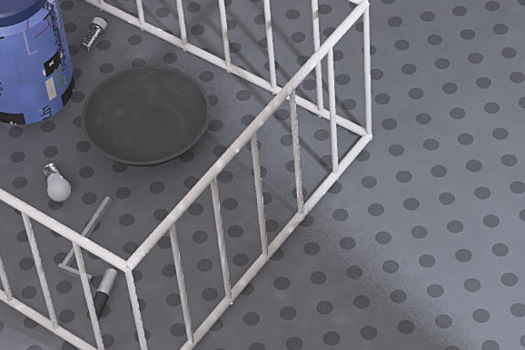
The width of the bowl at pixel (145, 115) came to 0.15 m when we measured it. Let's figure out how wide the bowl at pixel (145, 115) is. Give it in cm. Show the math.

Actual size = 15.0 cm, as given
Answer: 15.0 cm
